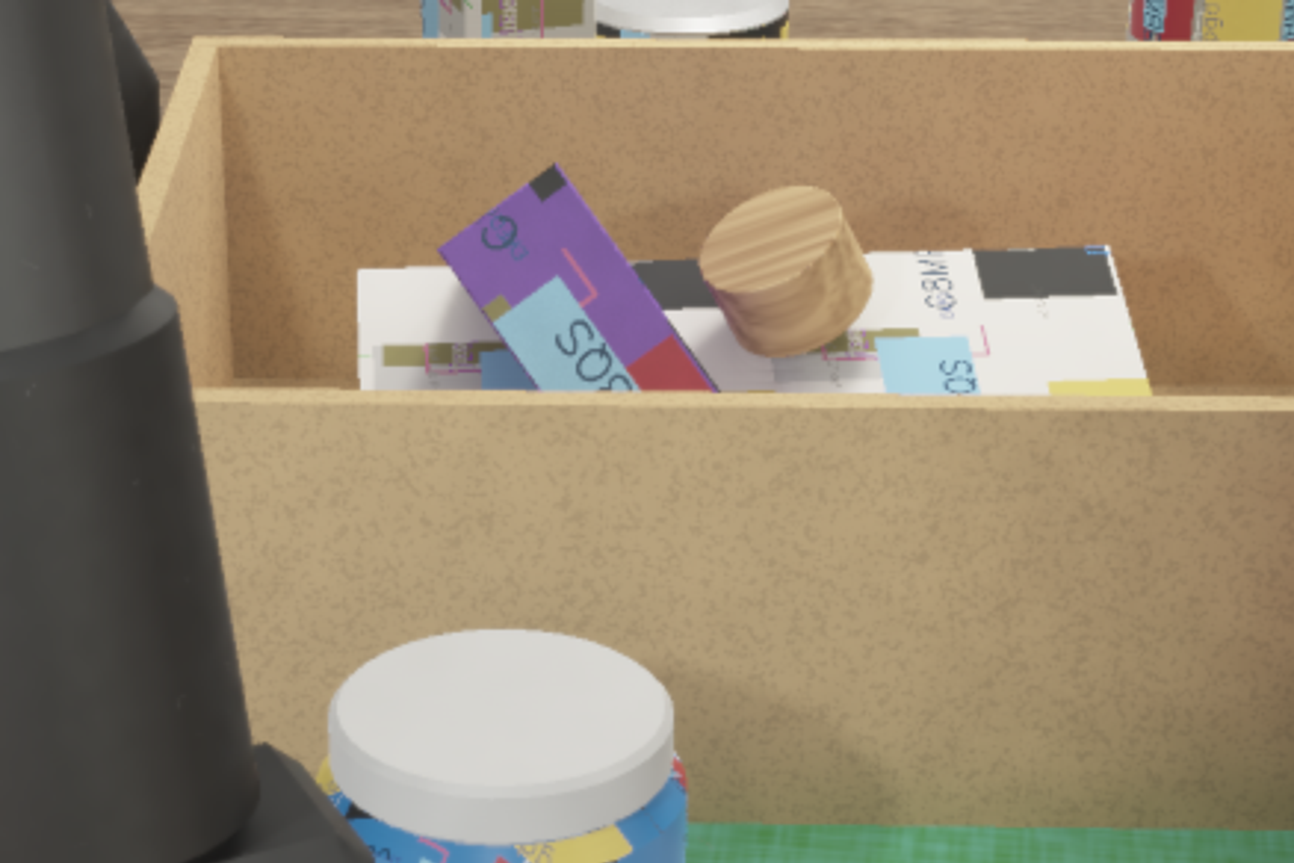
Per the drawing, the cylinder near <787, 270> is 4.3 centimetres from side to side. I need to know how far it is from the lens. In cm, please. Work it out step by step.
Actual size = 4.3 cm (as stated)
Opposite edges: (718, 306), (855, 237)
Apparent size = sqrt((855 - 718)^2 + (306 - 237)^2) = 153 px
Focal length: about 3380 px
Depth = focal length * actual size / apparent size = 3380 * 4.3 / 153 = 95.0 cm
